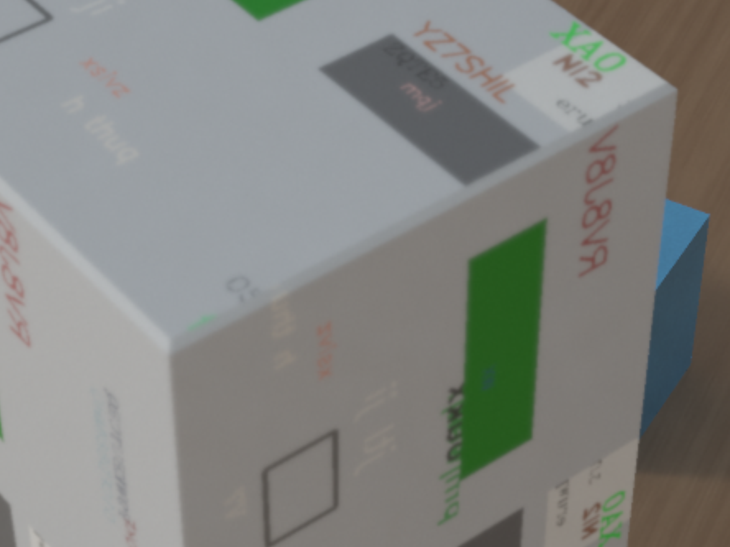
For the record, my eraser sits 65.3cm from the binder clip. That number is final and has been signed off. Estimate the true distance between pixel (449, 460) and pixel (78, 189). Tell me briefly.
roughly 5cm
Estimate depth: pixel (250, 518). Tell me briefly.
23.3cm or so.
